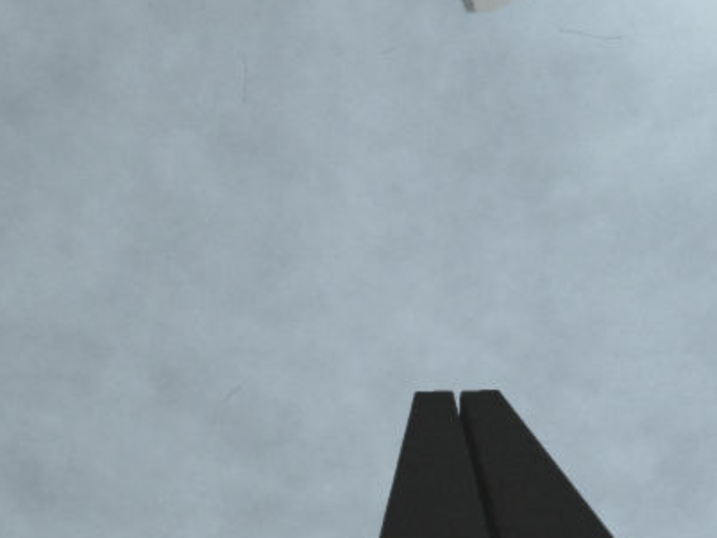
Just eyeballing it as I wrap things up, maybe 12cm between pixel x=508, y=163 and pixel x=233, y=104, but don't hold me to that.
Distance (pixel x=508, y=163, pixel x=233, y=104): 15cm
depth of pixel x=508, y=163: 37cm
